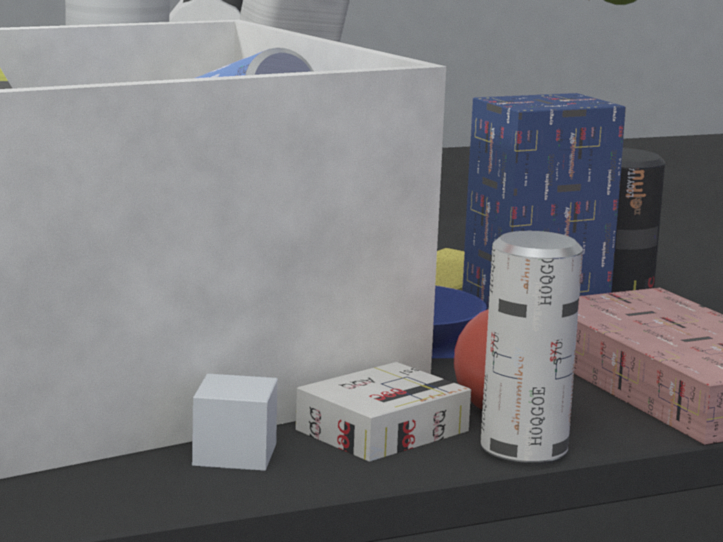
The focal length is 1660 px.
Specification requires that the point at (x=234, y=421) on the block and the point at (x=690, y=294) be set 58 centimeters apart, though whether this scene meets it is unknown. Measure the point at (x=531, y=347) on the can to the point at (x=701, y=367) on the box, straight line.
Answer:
Estimated: 14.9 centimeters.
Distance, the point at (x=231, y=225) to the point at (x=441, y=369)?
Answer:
It comes to 24 centimeters.
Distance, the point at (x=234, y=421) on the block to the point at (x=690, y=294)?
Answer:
They're about 54.8 centimeters apart.
